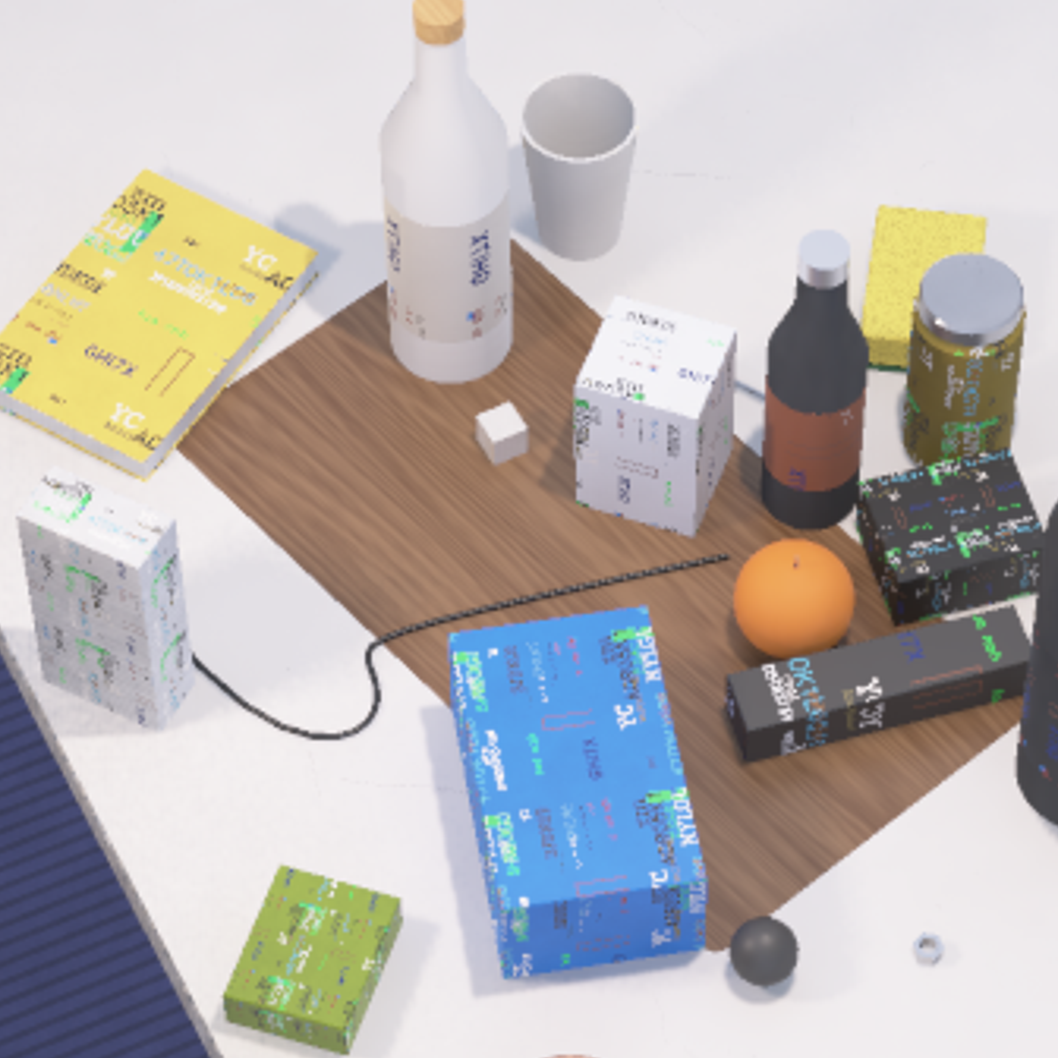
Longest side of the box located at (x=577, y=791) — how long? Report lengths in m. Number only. 0.2
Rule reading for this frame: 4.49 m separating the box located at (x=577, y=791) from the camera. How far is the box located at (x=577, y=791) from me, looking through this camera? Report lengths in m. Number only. 4.49
